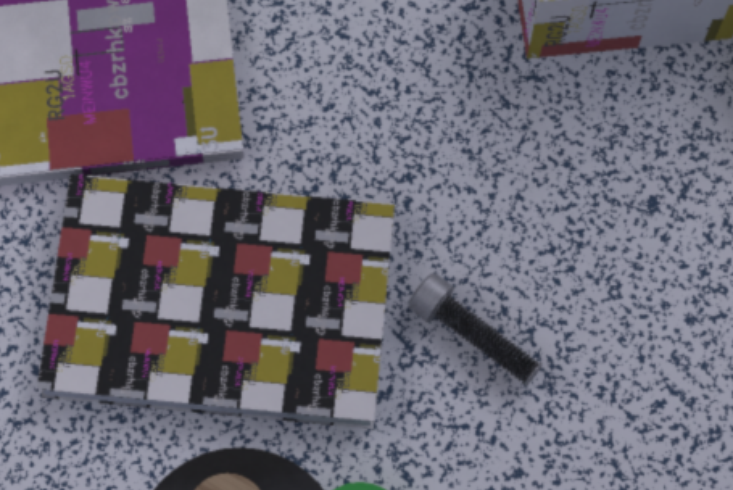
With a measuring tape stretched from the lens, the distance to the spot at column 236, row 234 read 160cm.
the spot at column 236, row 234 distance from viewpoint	160cm
